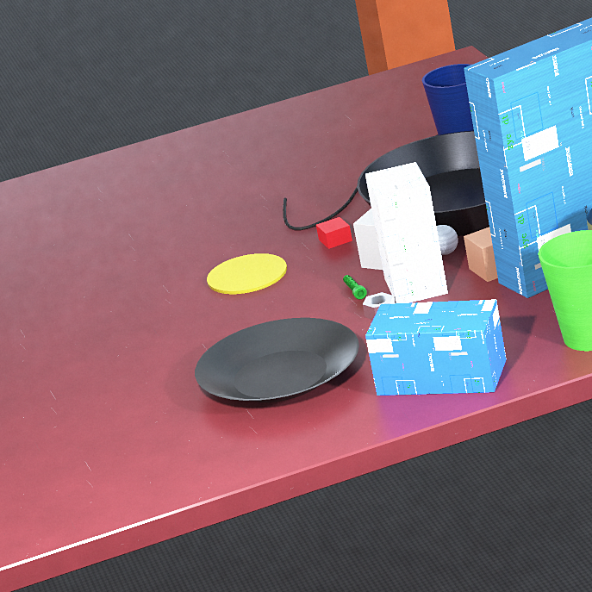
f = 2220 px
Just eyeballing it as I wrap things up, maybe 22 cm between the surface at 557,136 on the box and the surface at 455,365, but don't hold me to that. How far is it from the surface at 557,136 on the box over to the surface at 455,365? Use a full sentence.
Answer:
Measured point to point, the surface at 557,136 on the box and the surface at 455,365 are 30 cm apart.
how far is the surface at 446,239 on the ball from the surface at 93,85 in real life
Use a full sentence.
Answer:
The 3D distance between the surface at 446,239 on the ball and the surface at 93,85 comes to 314 cm.
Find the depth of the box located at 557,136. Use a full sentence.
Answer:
Measured from the camera, the box located at 557,136 is 244 cm away.
